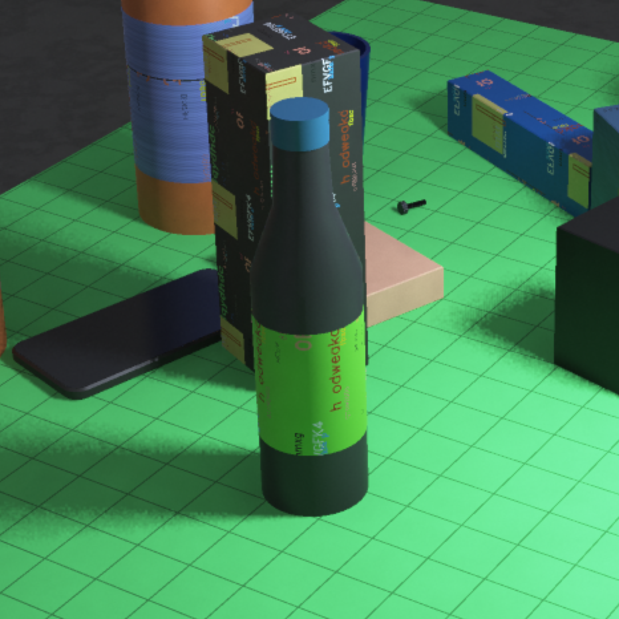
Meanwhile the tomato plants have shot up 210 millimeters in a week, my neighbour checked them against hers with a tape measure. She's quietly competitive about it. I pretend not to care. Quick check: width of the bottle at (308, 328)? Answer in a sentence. For the bottle at (308, 328), the width is 59 millimeters.
